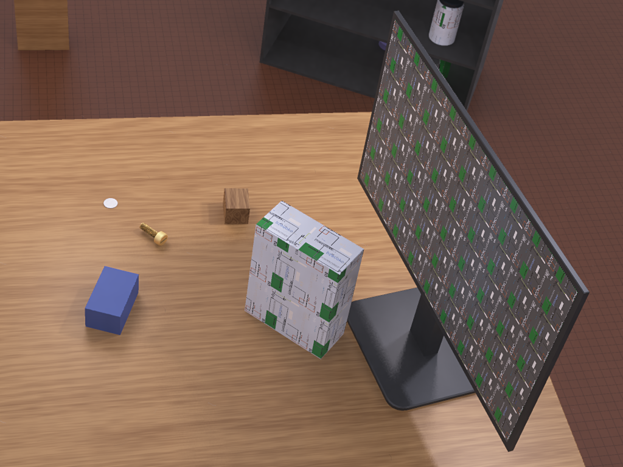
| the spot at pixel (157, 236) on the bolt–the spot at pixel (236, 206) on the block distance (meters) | 0.15 |
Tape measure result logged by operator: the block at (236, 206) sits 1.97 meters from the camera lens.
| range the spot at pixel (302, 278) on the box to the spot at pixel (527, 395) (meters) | 0.41 |
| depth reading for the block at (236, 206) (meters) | 1.97 |
